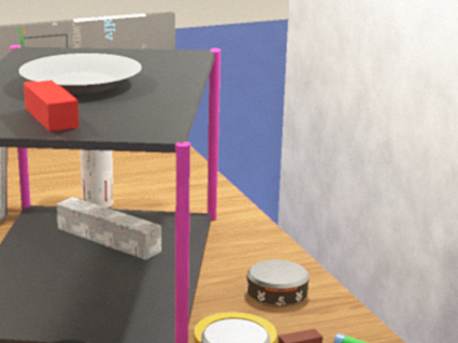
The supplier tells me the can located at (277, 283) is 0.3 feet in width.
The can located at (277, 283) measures 0.3 feet across.
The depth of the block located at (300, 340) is 4.5 feet.
